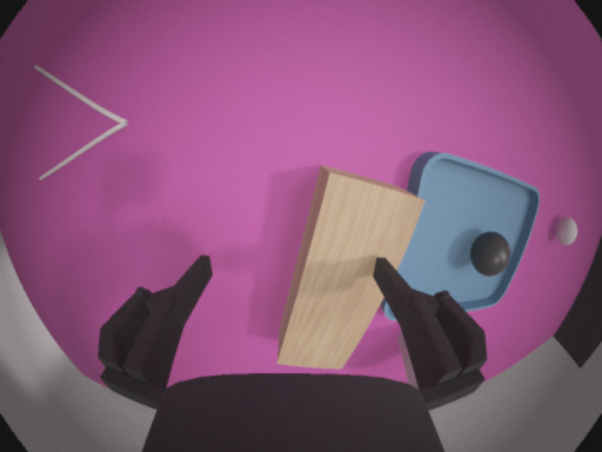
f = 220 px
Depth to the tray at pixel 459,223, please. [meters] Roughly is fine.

0.16m.

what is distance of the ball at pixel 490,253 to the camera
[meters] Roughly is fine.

0.14m.

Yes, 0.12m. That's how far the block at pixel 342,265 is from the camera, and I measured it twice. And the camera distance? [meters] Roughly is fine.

0.12m.

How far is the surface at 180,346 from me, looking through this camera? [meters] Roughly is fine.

0.21m.

